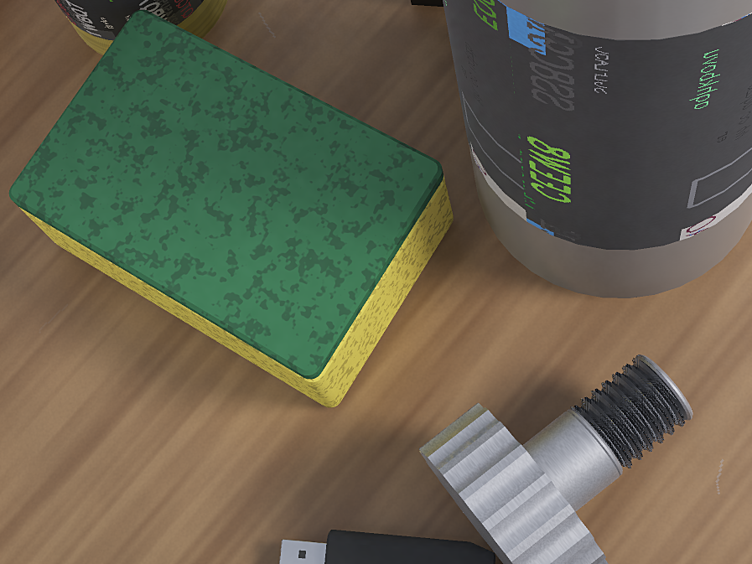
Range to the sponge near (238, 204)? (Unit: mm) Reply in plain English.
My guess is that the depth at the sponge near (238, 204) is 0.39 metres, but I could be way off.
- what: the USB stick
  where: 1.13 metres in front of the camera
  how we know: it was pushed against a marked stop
Its depth is about 368mm.
